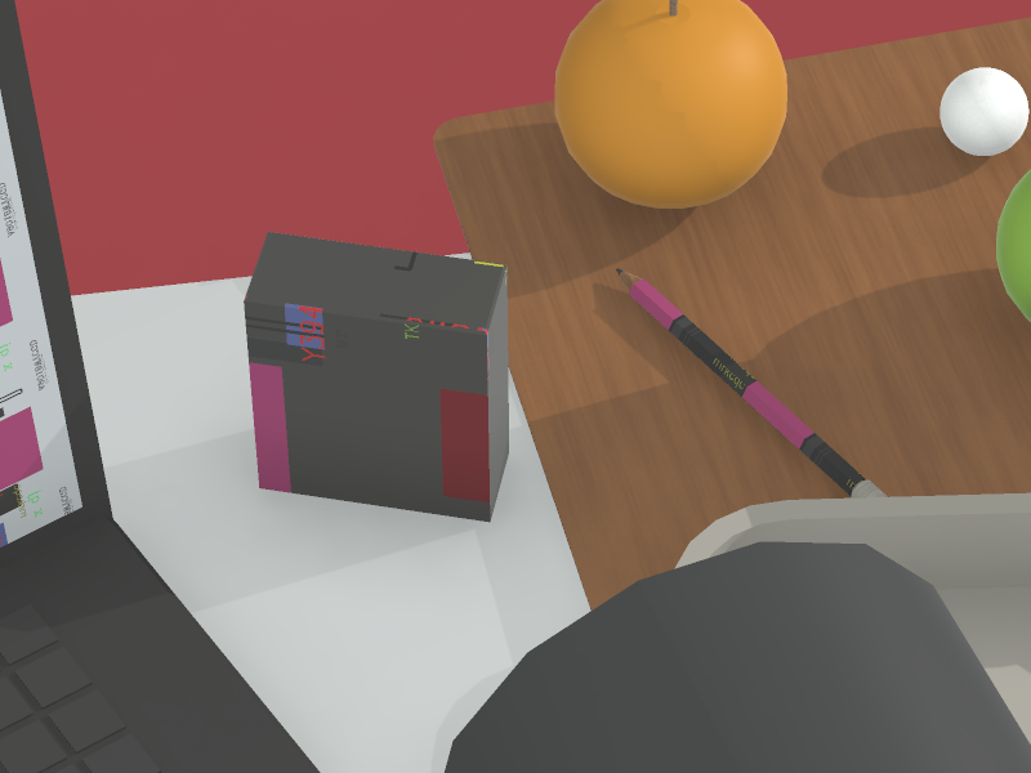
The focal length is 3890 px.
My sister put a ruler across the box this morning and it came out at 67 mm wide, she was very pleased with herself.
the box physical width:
67 mm.
